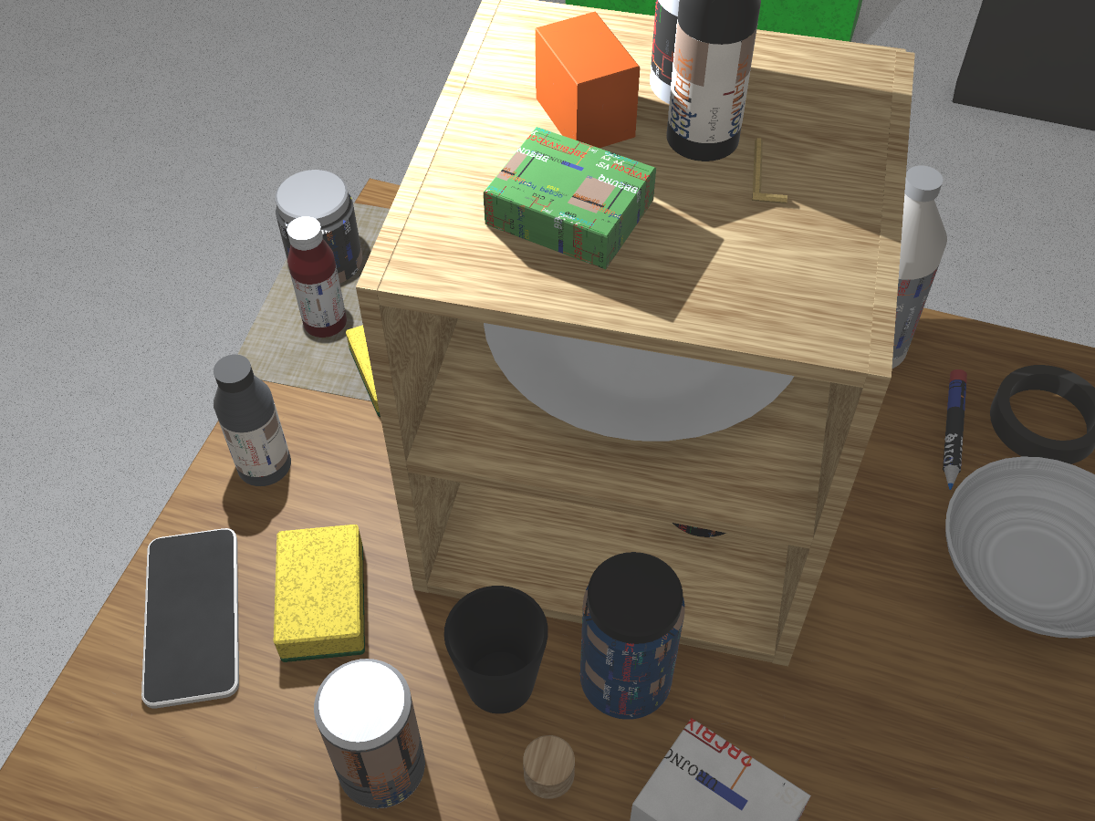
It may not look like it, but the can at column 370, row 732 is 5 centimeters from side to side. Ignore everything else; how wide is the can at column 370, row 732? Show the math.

Actual size = 5.0 cm (as stated)
There's nothing to calculate: the width is 5.0 cm.
